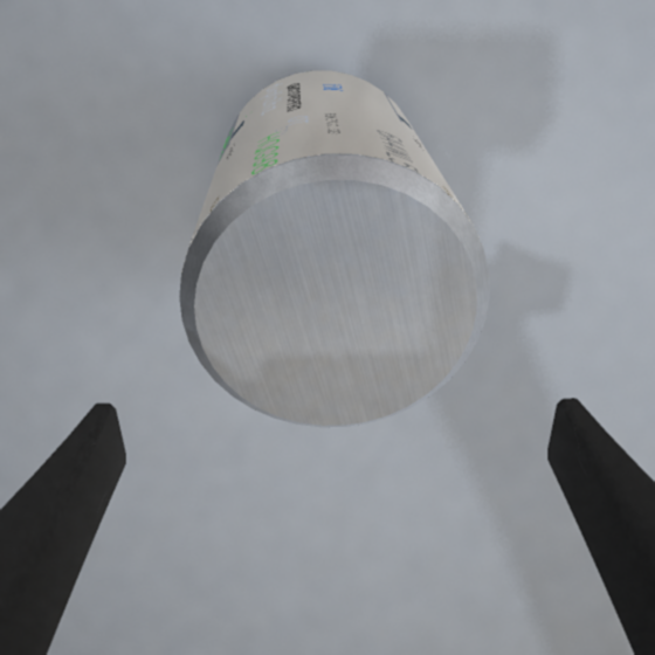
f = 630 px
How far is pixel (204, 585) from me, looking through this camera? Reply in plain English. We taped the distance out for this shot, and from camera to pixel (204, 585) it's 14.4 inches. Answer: No need to estimate: it's 14.4 inches.
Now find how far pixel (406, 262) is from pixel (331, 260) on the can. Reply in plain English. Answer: I get 0.7 inches.
